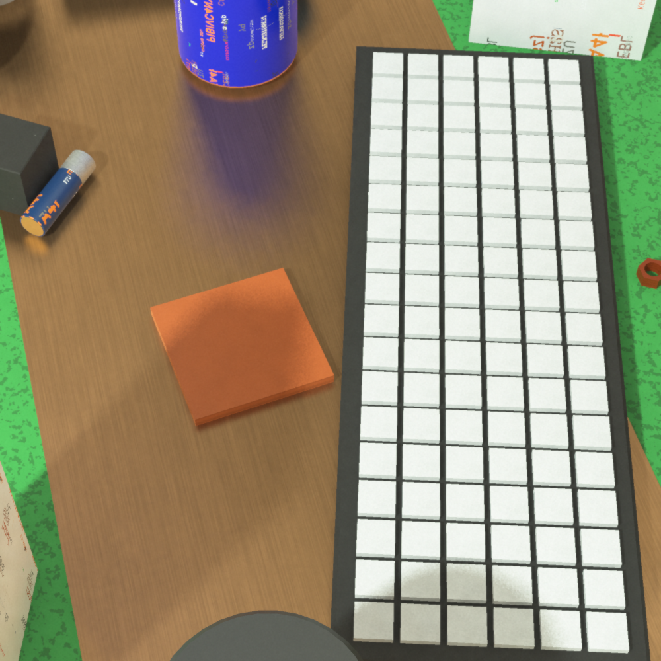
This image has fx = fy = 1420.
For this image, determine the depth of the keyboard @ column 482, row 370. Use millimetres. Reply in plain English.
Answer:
Maybe 652 millimetres.
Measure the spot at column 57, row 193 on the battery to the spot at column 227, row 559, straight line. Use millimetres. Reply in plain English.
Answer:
Somewhere around 217 millimetres.
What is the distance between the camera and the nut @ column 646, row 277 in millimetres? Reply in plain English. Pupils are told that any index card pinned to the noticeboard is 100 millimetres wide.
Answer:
694 millimetres or so.
